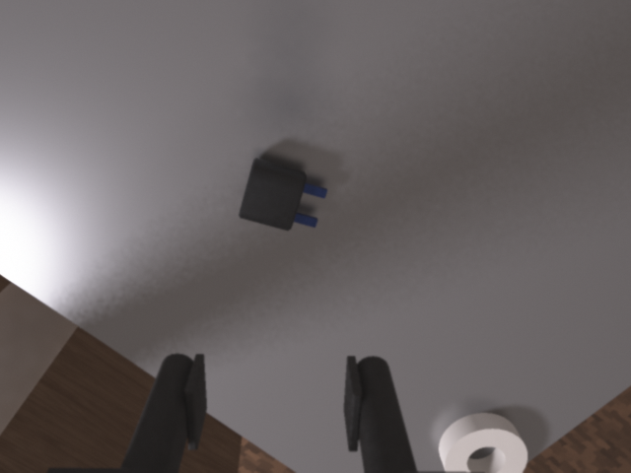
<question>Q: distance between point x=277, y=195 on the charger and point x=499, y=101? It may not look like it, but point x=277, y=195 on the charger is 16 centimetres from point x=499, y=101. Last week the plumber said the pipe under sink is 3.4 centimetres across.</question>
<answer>16 centimetres</answer>
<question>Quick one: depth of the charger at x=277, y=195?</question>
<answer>Around 34.3 centimetres</answer>
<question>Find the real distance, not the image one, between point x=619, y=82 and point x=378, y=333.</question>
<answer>Around 24.1 centimetres</answer>
